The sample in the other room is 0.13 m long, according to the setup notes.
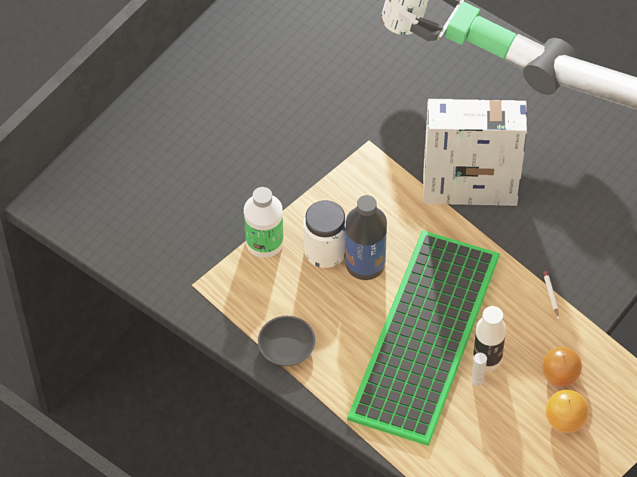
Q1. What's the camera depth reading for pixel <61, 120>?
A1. 3.37 m

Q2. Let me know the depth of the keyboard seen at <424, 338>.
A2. 3.22 m

